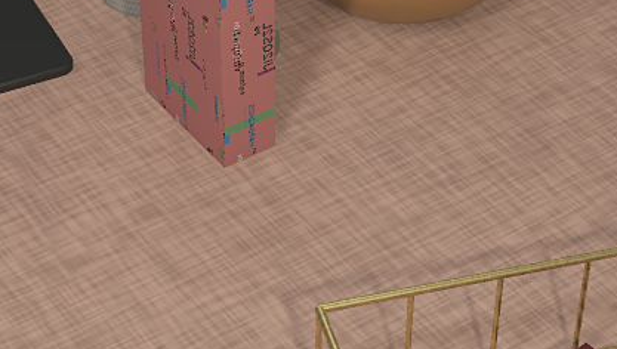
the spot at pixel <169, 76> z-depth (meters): 1.151
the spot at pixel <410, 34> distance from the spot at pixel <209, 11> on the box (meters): 0.215
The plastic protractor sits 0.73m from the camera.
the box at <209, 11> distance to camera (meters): 1.068
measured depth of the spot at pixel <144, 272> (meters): 1.065
